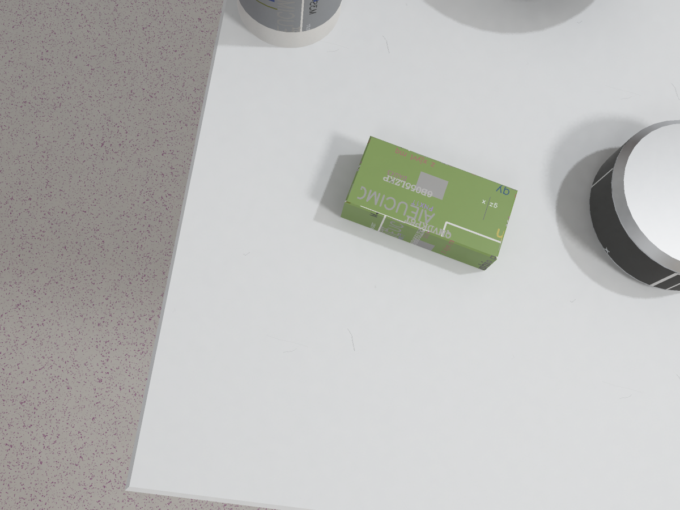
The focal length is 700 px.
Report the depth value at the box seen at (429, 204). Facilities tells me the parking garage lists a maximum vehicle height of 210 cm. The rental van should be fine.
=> About 35 cm from the camera.
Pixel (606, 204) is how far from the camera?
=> About 36 cm.
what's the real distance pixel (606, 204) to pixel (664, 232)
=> My estimate is 3 cm.
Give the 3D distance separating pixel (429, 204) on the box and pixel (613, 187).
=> I get 9 cm.
